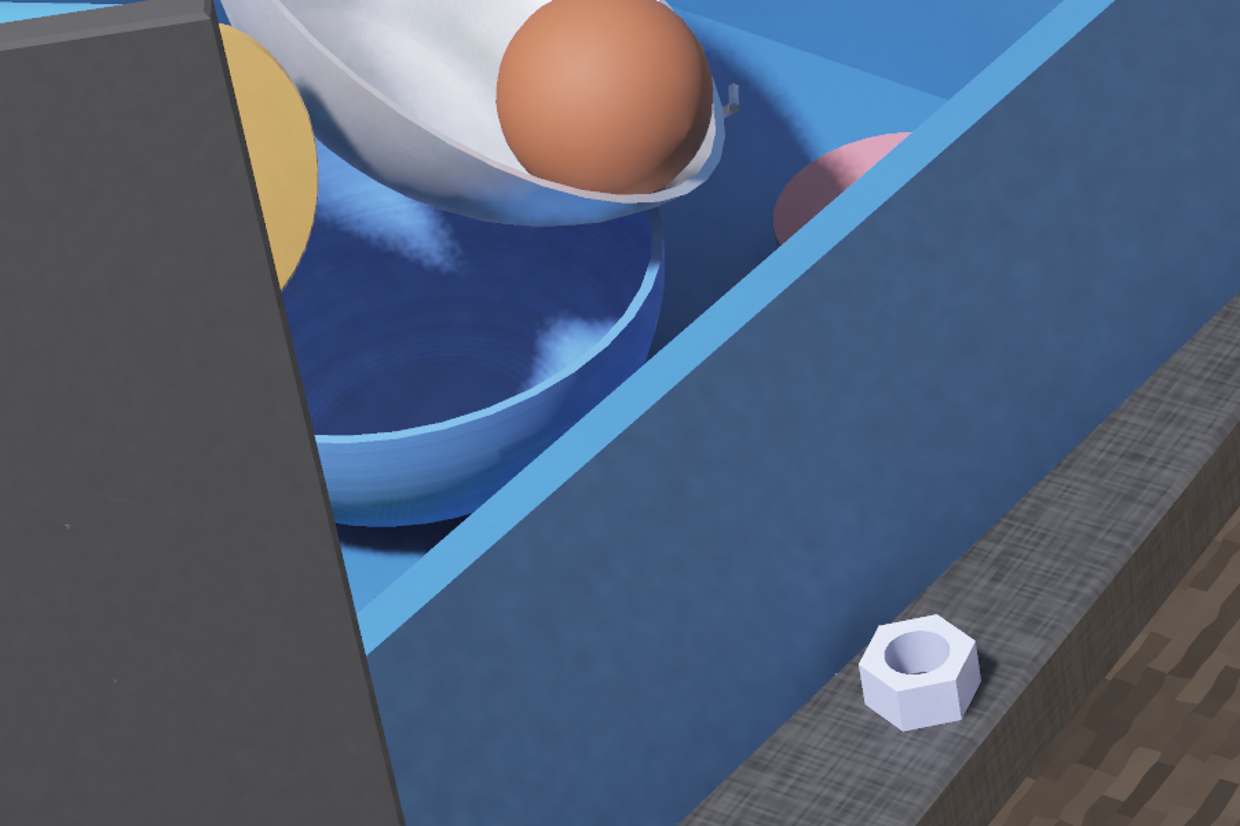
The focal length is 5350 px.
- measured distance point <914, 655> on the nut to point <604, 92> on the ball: 0.5 feet
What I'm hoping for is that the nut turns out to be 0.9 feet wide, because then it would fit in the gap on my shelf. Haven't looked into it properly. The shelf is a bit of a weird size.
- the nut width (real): 0.1 feet
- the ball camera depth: 4.5 feet
